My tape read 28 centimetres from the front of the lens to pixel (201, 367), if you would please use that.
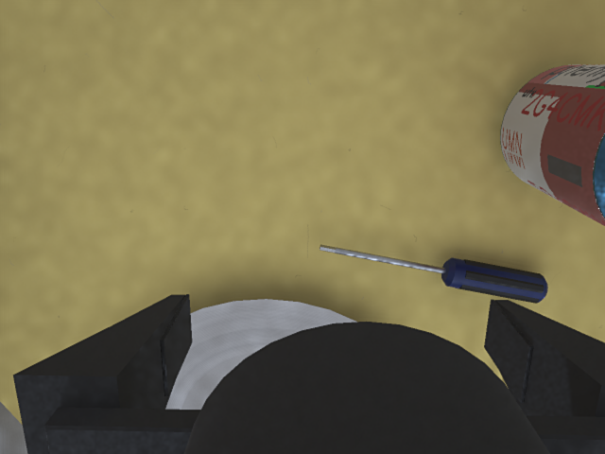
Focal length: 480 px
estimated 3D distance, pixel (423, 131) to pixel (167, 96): 12.8 centimetres.
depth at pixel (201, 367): 28 centimetres.
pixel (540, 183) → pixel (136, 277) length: 20.9 centimetres.
